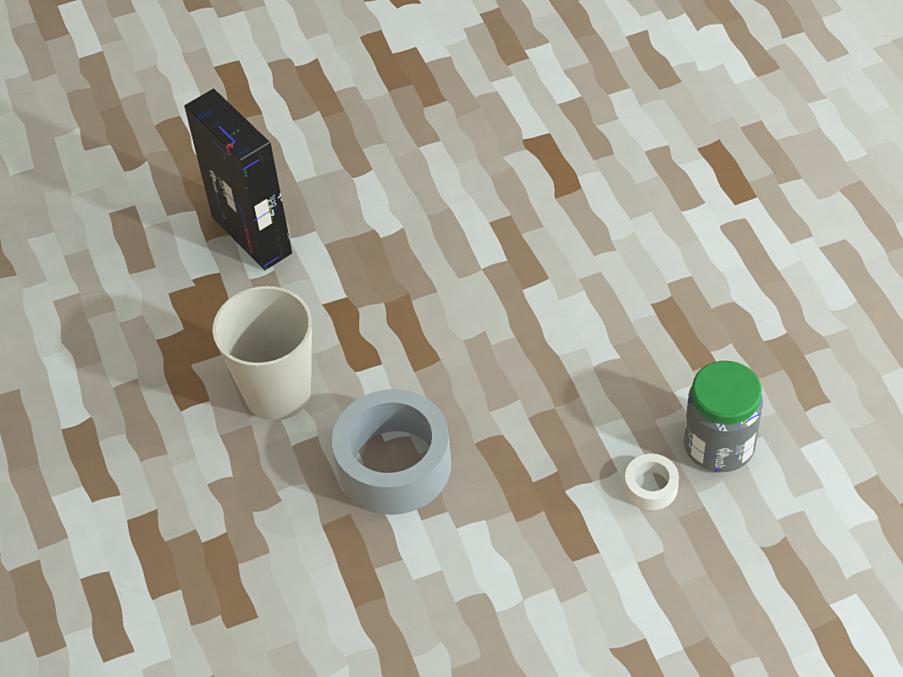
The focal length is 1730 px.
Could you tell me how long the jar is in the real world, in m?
approximately 0.11 metres
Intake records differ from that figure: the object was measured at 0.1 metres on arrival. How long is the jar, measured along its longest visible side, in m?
0.1 metres
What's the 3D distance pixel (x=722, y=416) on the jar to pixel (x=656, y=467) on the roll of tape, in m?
approximately 0.09 metres
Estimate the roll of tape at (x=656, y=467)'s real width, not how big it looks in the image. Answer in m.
approximately 0.05 metres
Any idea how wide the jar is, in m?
approximately 0.06 metres
